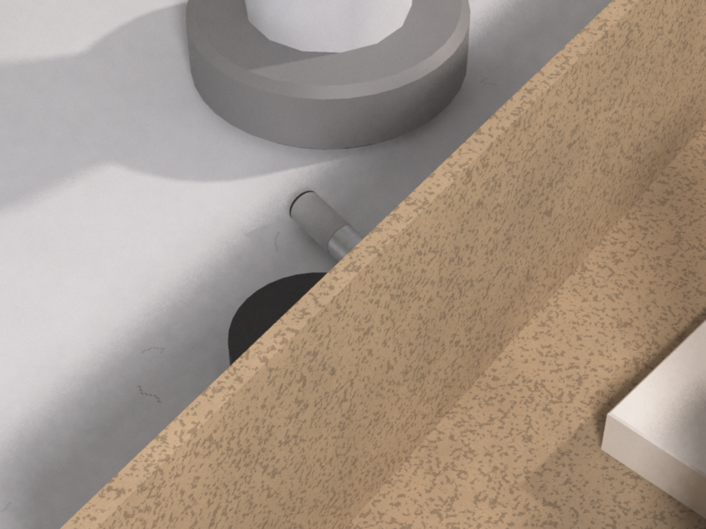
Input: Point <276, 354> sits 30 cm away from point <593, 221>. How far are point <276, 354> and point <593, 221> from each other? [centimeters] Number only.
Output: 30
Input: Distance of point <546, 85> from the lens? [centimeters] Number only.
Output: 70.8
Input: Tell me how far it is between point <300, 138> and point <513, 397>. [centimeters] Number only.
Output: 22.3
